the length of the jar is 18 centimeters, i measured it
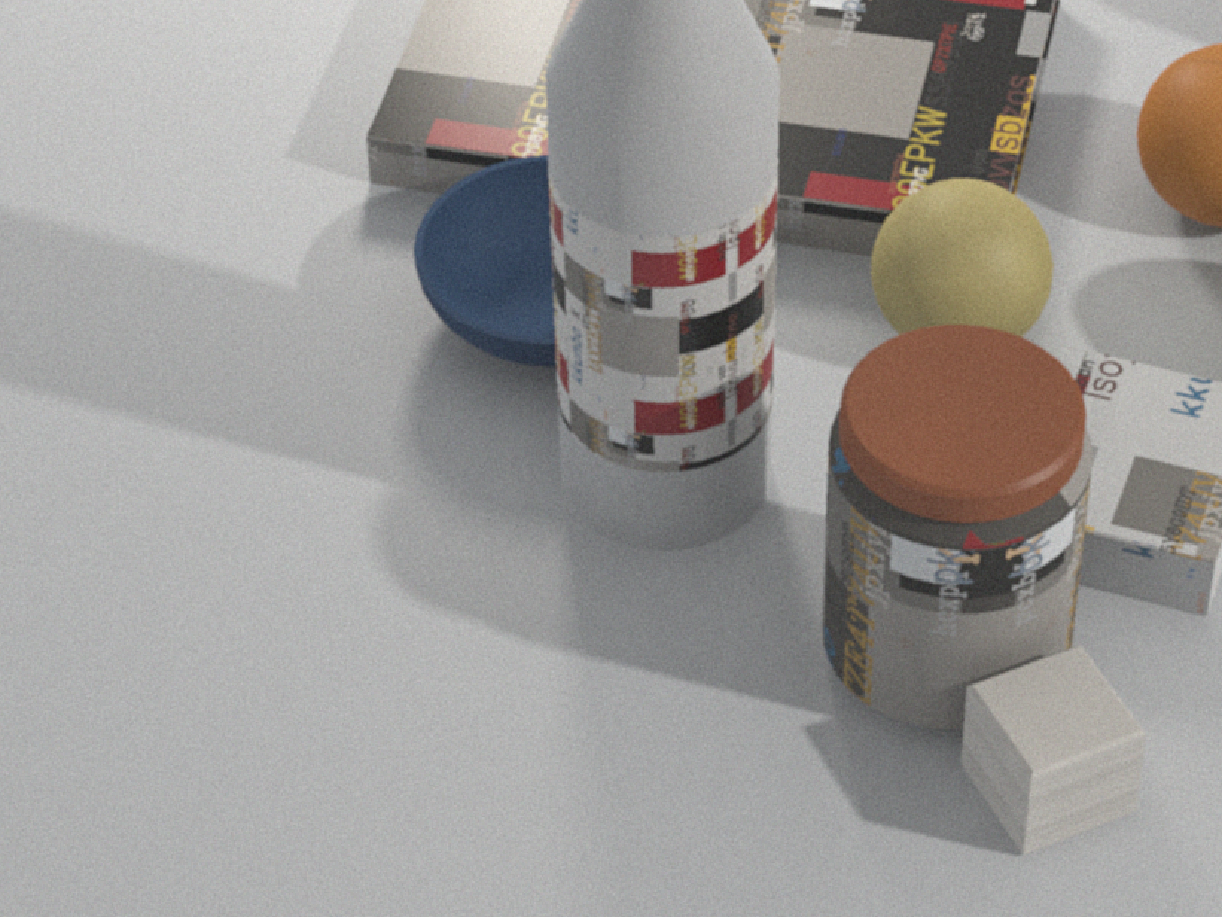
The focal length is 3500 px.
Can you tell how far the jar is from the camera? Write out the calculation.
Physical size = 18.0 cm (your figure)
Edge pixels: (949, 729), (964, 325)
Size in the image = sqrt((964 - 949)**2 + (729 - 325)**2) = 404 px
Distance from the camera = focal length * physical size / size in the image = 3500 * 18.0 / 404 = 155.9 cm
